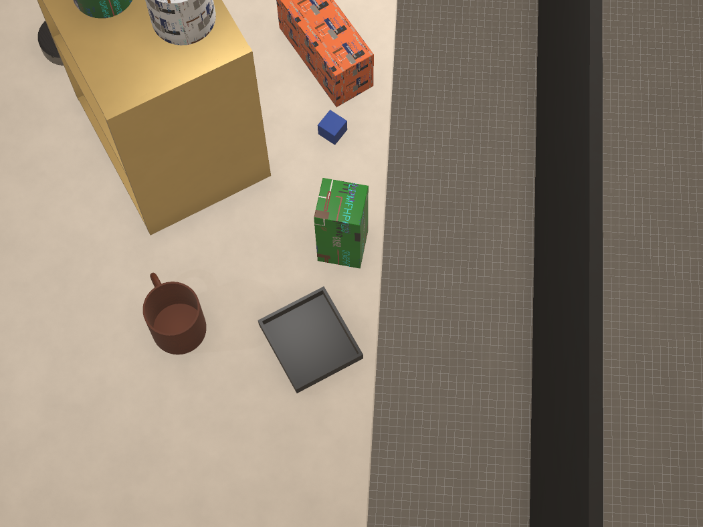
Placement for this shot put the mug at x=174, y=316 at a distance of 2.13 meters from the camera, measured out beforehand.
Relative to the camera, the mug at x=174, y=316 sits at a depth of 2.13 meters.
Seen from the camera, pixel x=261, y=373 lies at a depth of 2.1 meters.
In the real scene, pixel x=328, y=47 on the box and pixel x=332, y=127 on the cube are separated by 0.12 meters, point to point.
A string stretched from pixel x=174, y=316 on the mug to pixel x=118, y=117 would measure 0.41 meters.
